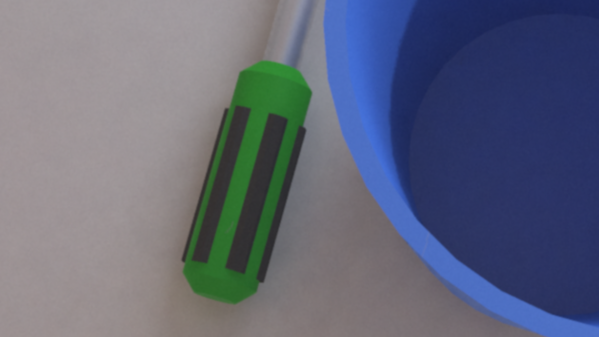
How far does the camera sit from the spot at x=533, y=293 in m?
0.39

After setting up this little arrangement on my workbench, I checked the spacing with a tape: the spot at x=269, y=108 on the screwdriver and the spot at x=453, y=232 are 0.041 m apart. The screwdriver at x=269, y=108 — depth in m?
0.383

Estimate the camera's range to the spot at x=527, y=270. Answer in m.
0.388

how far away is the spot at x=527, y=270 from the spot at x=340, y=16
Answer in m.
0.114

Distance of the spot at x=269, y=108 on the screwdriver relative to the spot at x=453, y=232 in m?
0.041

